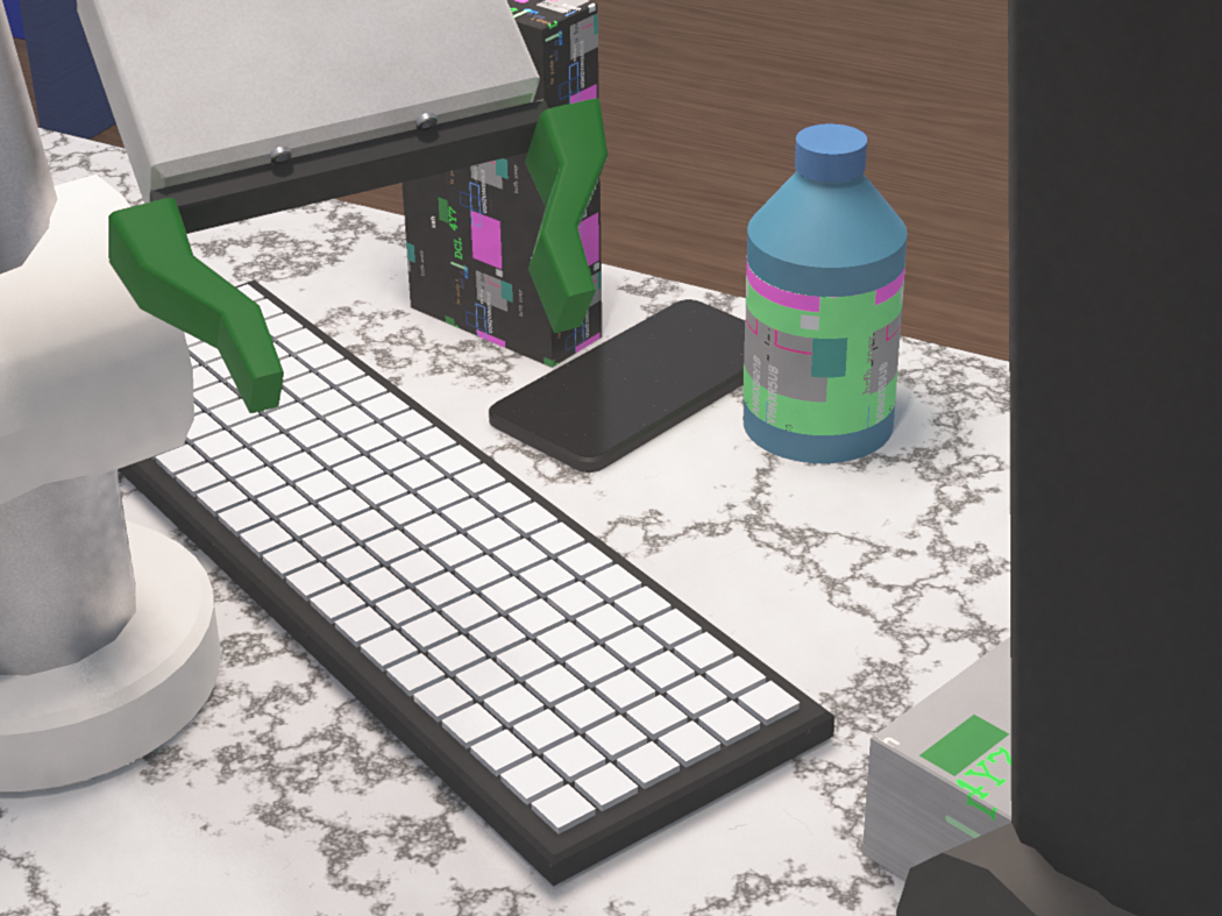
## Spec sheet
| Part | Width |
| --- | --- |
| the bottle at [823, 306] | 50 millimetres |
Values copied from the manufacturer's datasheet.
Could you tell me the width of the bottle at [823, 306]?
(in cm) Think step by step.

Physical span = 5.0 cm (as stated)
So the width is 5.0 cm.
